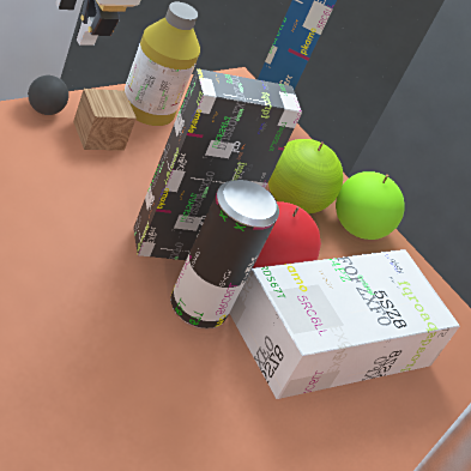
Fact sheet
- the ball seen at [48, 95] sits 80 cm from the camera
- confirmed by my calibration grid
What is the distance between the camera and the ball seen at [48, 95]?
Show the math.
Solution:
Distance ~ 80.0 cm (from the question)
No estimate is needed, so the answer is 80.0 cm.
